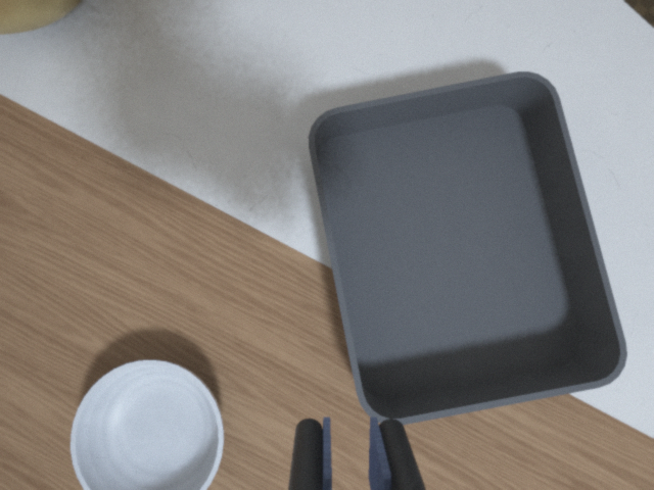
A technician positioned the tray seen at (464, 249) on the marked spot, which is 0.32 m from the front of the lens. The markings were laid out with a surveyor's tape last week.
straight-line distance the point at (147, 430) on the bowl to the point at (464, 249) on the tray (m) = 0.301
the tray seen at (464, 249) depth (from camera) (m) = 0.32
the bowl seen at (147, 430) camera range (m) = 0.312
